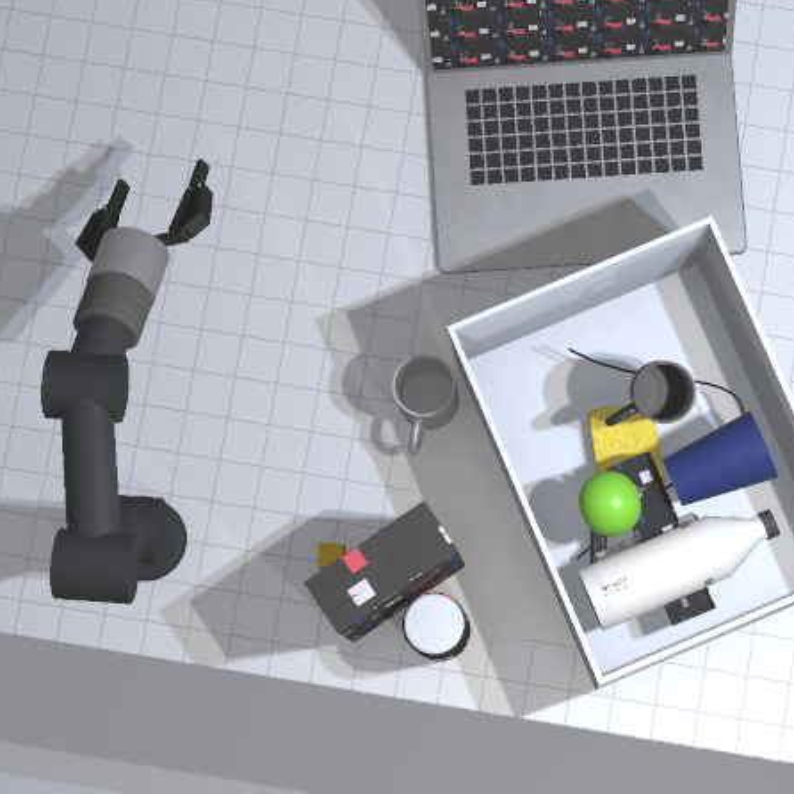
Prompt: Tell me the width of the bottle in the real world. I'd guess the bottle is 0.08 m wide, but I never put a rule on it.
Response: 0.07 m

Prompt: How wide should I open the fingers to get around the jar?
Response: 0.07 m

